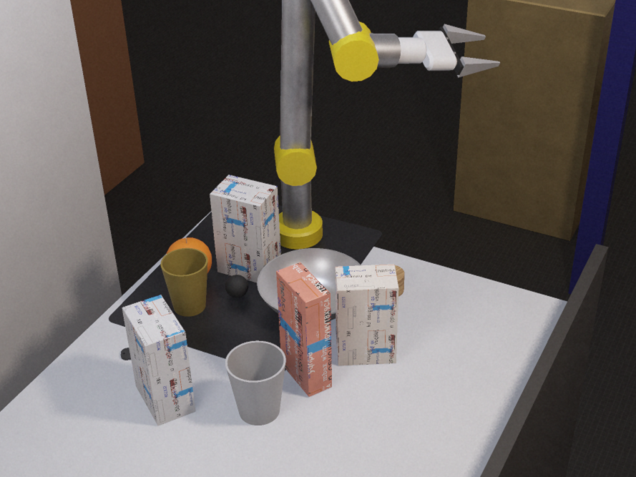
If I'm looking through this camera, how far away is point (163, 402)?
Its depth is about 147 cm.
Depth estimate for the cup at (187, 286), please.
Approximately 164 cm.
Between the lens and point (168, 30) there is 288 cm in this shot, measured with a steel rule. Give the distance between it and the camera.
288 cm from the camera.
